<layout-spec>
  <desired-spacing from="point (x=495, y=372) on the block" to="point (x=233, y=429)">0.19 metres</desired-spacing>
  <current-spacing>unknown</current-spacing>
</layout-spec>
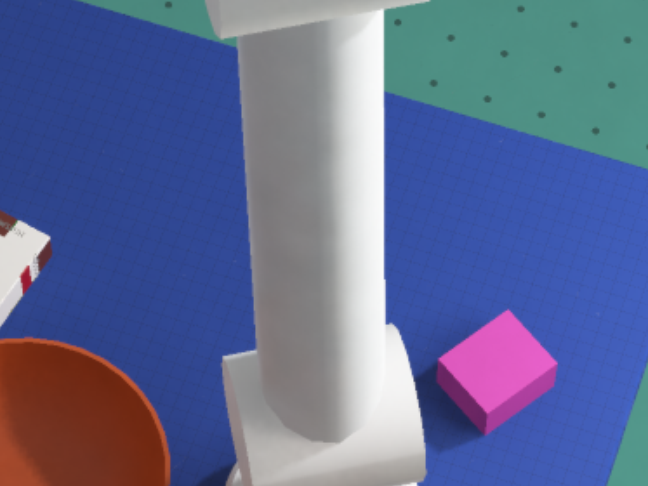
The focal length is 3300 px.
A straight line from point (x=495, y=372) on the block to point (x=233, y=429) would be 0.21 metres long.
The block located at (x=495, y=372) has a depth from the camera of 2.06 metres.
